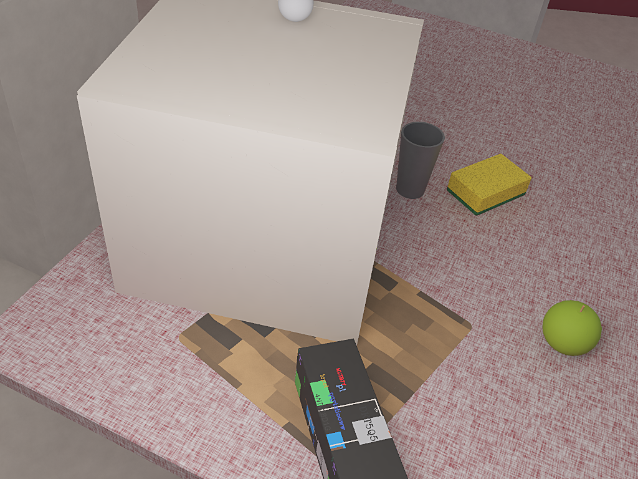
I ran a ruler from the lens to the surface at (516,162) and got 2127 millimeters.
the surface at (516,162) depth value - 2127 millimeters
